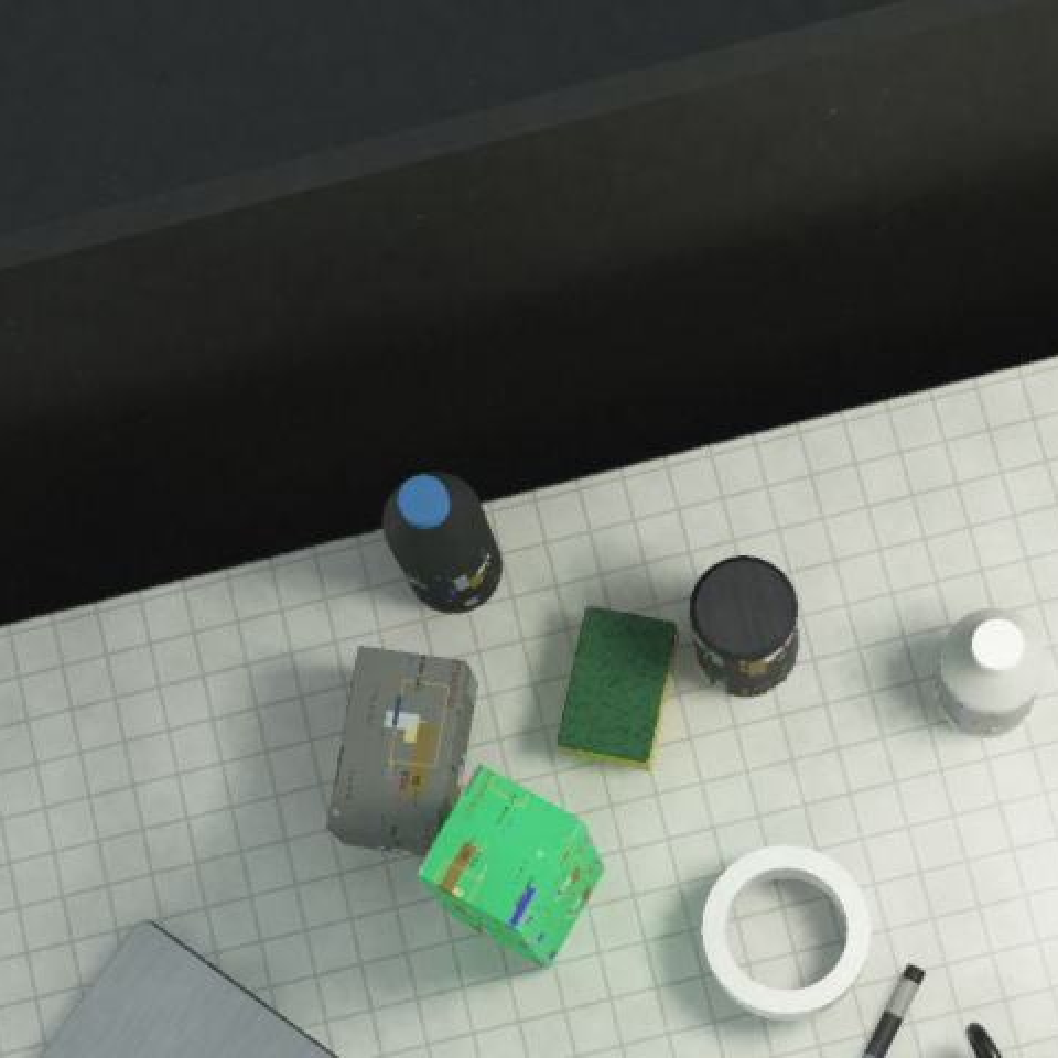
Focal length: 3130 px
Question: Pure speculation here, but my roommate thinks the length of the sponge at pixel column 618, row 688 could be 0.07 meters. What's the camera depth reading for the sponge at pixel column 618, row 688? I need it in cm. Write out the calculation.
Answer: Real size ≈ 9.6 cm
Opposite edges: (603, 762), (633, 615)
Size in pixels = √((633 − 603)² + (762 − 615)²) = 150 px
Depth = focal length × real size ÷ size in pixels = 3130 × 9.6 ÷ 150 = 200.3 cm
